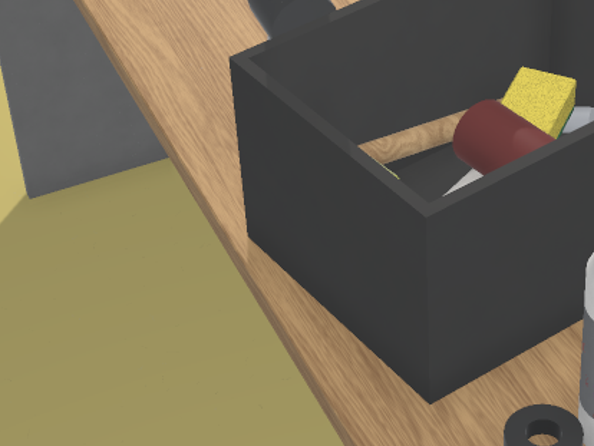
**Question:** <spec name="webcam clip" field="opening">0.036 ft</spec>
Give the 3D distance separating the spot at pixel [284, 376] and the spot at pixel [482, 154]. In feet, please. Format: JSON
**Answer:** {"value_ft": 3.7}

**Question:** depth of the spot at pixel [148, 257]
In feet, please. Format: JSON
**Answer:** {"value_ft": 9.8}

